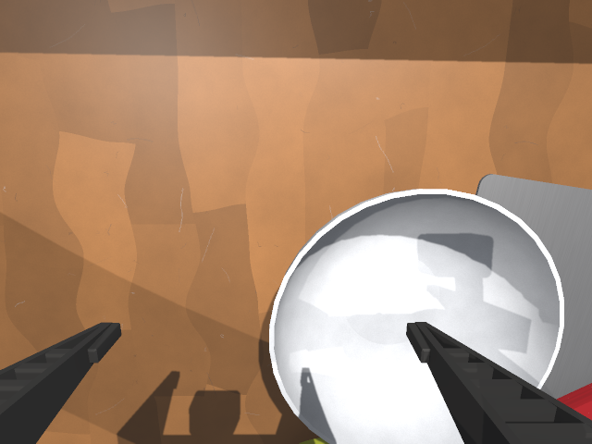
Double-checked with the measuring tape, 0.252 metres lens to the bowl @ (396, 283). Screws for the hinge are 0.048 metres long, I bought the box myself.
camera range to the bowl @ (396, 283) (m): 0.252
